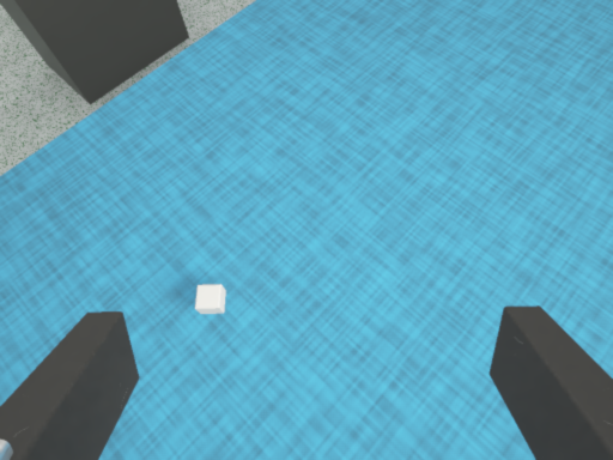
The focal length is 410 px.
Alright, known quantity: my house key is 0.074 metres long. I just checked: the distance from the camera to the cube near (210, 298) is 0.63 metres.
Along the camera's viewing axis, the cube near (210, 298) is 0.63 metres out.
